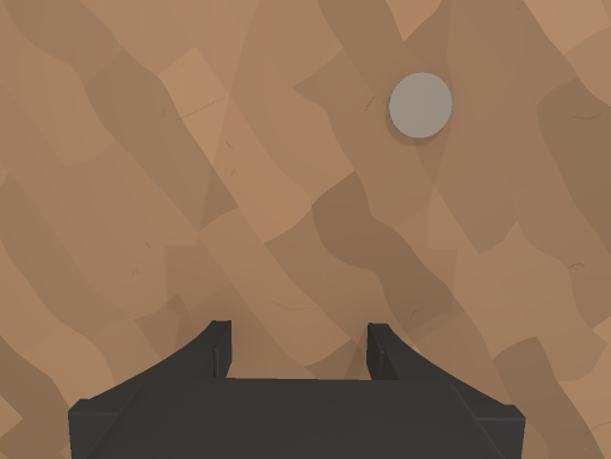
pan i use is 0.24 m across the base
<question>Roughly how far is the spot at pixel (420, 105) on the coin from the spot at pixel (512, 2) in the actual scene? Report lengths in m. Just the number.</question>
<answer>0.045</answer>
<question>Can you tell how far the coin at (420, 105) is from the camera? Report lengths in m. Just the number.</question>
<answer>0.136</answer>
